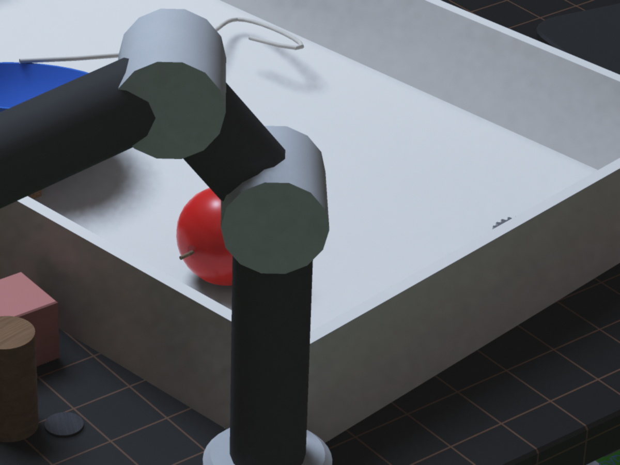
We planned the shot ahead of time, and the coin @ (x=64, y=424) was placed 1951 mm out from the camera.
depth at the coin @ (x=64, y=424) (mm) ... 1951
